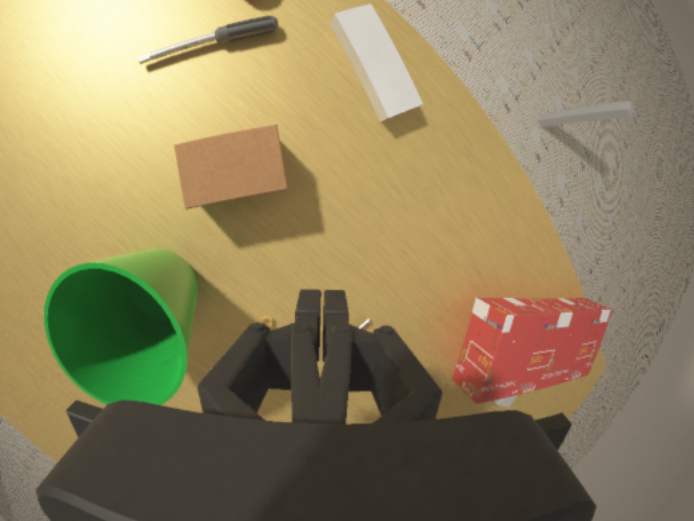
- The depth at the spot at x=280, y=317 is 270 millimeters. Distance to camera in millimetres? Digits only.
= 270
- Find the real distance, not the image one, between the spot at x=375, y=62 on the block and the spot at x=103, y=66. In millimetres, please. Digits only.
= 233
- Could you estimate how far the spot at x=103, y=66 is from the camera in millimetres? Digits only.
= 177
